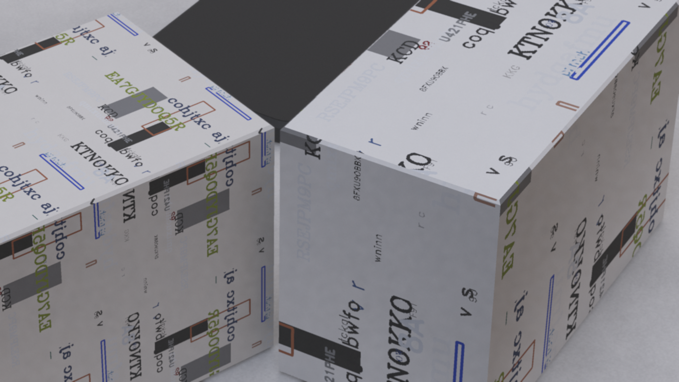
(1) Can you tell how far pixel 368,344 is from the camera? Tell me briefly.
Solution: Roughly 59.1 centimeters from the viewpoint.
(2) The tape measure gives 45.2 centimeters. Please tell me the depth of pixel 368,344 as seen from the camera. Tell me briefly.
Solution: 45.2 centimeters.
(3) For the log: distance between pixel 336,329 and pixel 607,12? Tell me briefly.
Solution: I get 8.6 centimeters.
